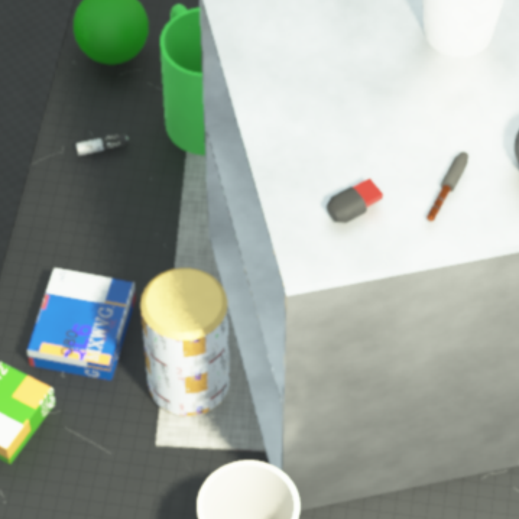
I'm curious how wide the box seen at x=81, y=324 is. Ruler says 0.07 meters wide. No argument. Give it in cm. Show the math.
Actual size ≈ 7.0 cm (from the question)
Answer: 7.0 cm
